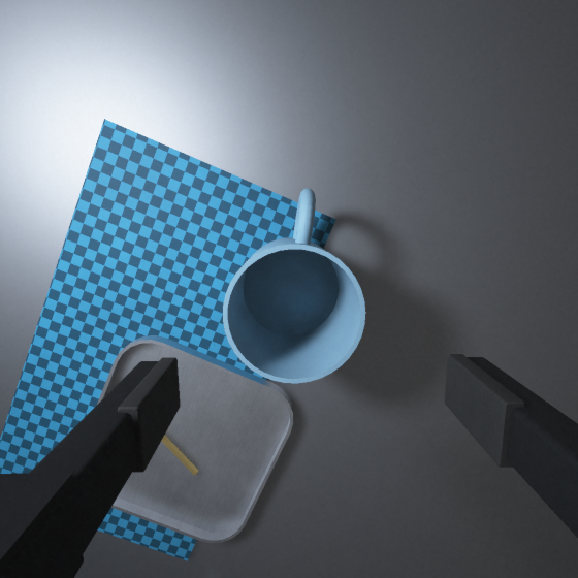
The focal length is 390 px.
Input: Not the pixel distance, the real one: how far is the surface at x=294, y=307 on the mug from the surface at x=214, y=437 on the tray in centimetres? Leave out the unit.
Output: 14.3
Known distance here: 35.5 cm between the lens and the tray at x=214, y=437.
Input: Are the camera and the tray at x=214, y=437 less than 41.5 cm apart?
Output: yep
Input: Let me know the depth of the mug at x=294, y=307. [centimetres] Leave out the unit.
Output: 33.4
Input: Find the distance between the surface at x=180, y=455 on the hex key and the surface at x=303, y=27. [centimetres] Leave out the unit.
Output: 37.7
